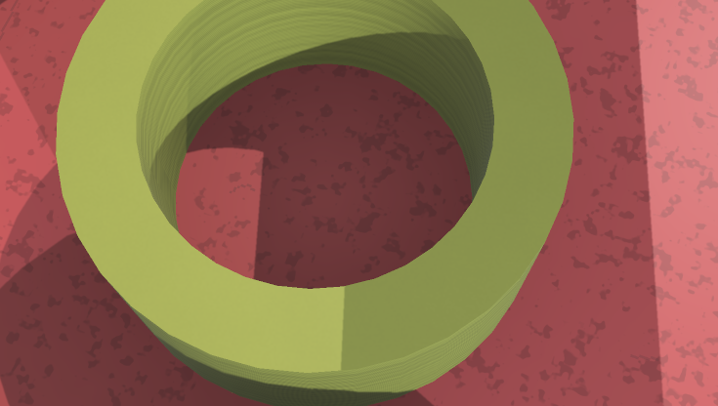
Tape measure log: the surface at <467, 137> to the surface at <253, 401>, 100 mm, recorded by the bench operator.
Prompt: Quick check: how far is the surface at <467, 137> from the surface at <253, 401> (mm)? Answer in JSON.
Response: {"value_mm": 100}

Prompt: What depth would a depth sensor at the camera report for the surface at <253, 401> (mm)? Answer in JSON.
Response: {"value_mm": 292}

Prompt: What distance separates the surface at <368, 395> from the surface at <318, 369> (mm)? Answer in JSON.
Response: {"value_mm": 43}

